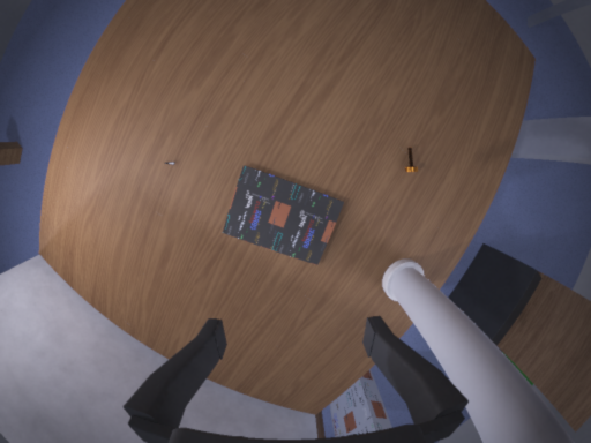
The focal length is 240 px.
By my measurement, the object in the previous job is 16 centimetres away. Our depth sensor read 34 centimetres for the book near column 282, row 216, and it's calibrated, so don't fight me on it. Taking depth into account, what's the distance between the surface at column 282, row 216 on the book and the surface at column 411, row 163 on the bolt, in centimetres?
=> about 21.2 centimetres
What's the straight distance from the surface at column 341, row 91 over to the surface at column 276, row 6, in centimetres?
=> about 18.9 centimetres
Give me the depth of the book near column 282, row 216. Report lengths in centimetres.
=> 34 centimetres
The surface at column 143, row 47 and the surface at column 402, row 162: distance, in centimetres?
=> about 48.5 centimetres
